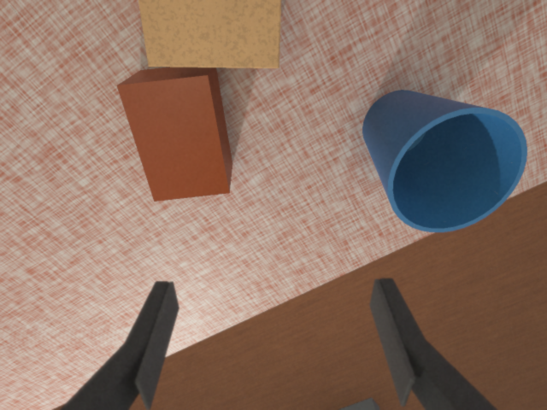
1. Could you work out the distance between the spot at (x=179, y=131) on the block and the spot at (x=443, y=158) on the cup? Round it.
approximately 0.19 m
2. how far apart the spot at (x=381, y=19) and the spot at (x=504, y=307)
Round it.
approximately 1.87 m
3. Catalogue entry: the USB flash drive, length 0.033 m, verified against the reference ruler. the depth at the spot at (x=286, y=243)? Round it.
approximately 0.33 m
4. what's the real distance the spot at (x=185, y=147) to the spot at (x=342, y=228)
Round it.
approximately 0.17 m
